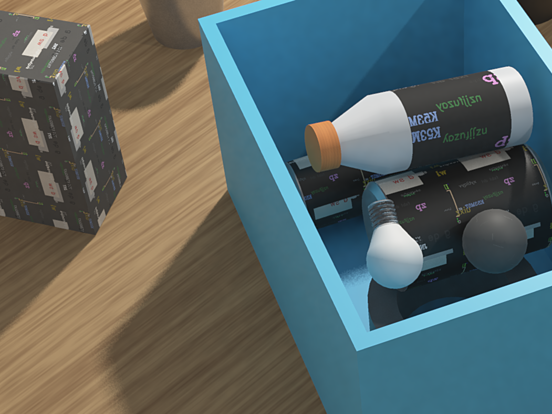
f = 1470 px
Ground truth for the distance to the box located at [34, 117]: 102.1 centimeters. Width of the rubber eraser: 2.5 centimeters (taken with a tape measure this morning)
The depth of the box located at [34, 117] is 102.1 centimeters.
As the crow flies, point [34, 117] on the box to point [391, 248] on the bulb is 28.4 centimeters.
